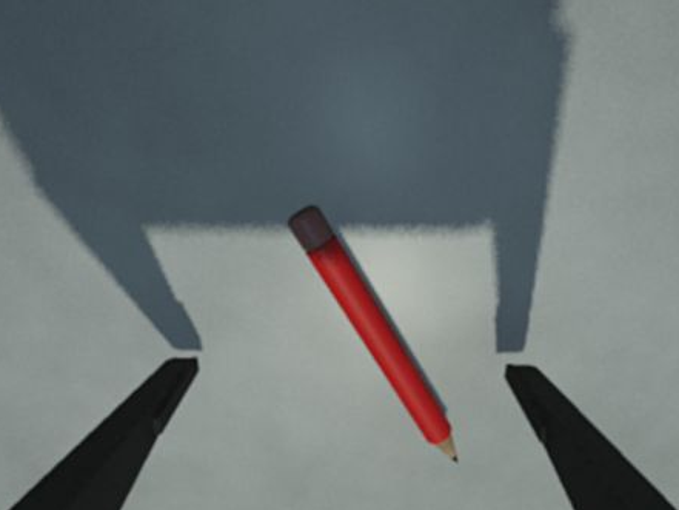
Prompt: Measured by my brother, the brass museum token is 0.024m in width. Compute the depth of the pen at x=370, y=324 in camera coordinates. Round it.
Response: Around 0.1m.

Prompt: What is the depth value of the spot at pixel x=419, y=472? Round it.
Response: Around 0.13m.

